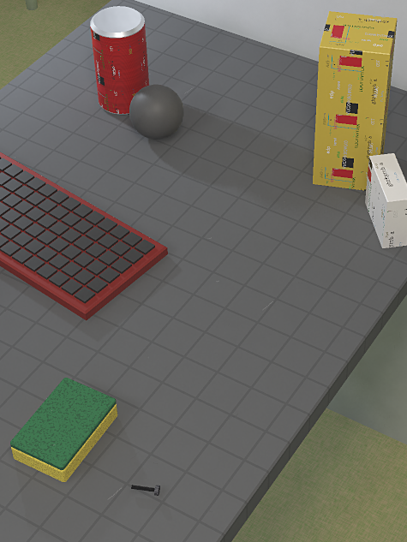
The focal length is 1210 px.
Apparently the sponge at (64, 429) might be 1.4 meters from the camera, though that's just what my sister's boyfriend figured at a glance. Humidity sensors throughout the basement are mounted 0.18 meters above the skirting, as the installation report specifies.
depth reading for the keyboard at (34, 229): 1.358 meters
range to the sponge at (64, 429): 1.143 meters
